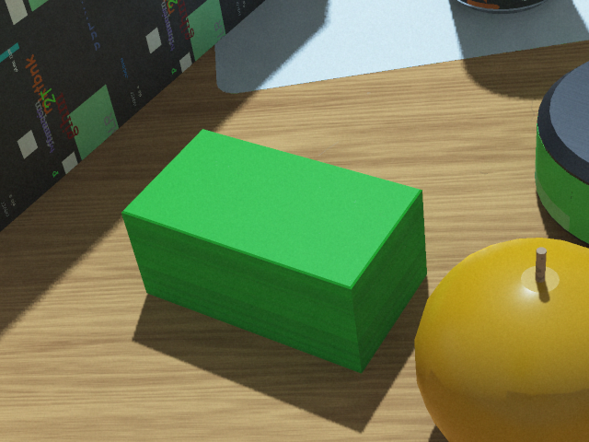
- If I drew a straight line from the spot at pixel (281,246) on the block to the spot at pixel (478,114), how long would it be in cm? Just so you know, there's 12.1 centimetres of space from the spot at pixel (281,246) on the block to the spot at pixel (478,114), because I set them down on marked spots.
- 12.1 centimetres
